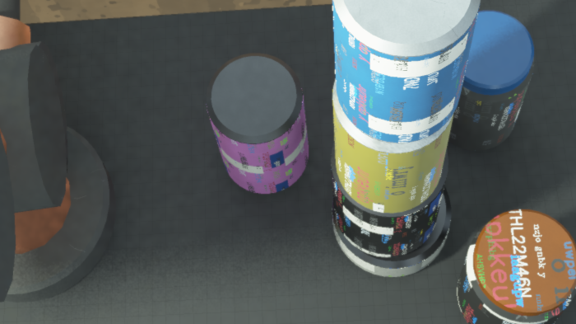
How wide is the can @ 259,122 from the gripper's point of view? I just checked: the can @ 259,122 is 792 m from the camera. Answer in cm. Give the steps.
792 m can't be right, so I'll go by the picture.
Distance from the camera ≈ 79.2 cm
Edge pixels: (213, 130), (304, 117)
Apparent span = √((304 − 213)² + (130 − 117)²) = 92 px
Focal length ≈ 1170 px
True span = distance from the camera × apparent span ÷ focal length = 79.2 × 92 ÷ 1170 = 6.2 cm
